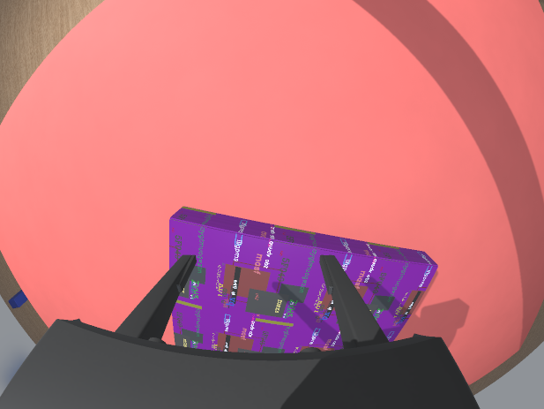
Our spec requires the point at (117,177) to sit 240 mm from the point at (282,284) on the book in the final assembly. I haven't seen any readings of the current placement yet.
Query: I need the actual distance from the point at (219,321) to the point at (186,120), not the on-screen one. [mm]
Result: 176 mm
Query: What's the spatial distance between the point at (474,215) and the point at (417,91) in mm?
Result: 143 mm
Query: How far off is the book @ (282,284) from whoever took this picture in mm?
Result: 179 mm
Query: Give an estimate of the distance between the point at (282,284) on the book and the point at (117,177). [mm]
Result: 174 mm
